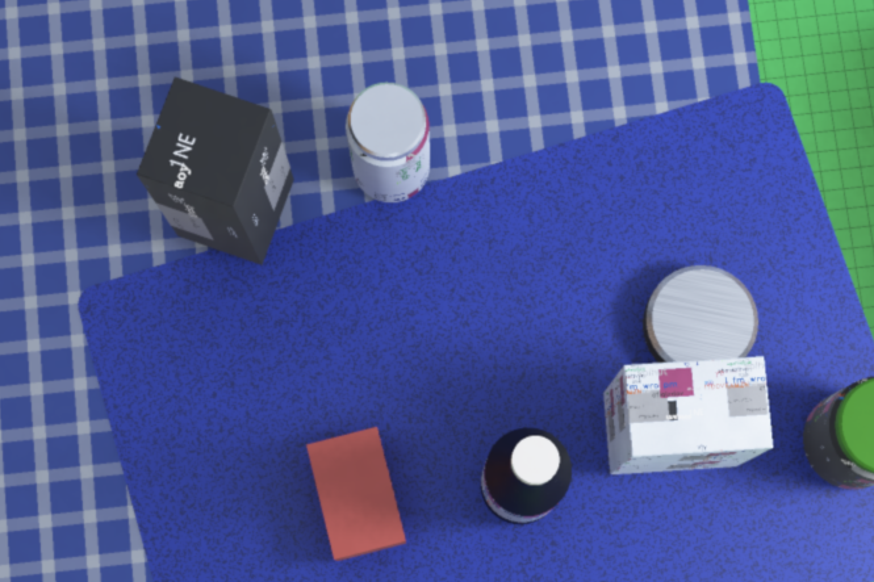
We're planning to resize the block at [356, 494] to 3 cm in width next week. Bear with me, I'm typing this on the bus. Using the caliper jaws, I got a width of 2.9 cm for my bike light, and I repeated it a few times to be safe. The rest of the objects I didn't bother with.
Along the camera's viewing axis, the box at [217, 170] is 125 cm out.
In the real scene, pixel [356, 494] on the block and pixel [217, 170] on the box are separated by 28 cm, point to point.
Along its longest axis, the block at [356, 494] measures 9 cm.
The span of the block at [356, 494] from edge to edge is 5 cm.
